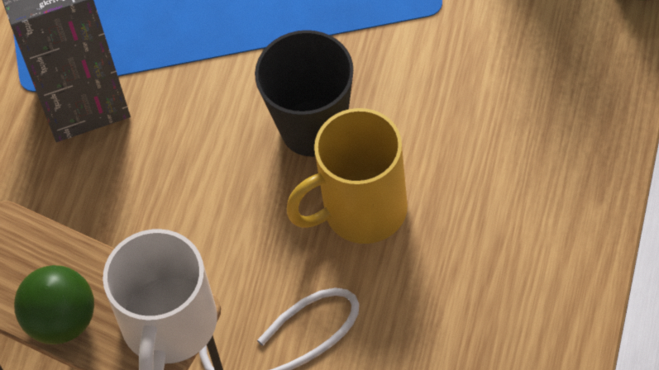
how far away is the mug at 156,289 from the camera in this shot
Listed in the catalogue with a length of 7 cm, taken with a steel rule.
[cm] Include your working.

Actual size ≈ 7.0 cm (from the question)
Opposite edges: (137, 233), (186, 359)
Size in pixels = √((186 − 137)² + (359 − 233)²) = 135 px
Focal length ≈ 2070 px
Depth = focal length × actual size ÷ size in pixels = 2070 × 7.0 ÷ 135 = 107.3 cm
